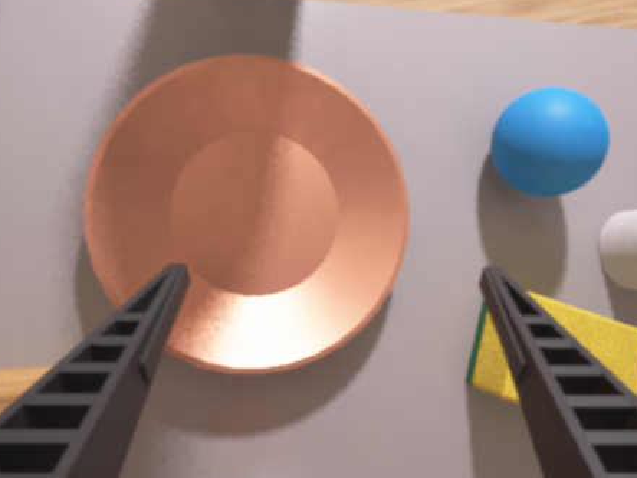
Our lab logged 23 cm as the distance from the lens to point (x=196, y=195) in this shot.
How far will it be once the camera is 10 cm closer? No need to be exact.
13 cm.
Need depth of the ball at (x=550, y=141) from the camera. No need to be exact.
About 22 cm.
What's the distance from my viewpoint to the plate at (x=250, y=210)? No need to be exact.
About 24 cm.
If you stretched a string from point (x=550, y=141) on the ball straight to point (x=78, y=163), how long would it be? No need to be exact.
About 23 cm.
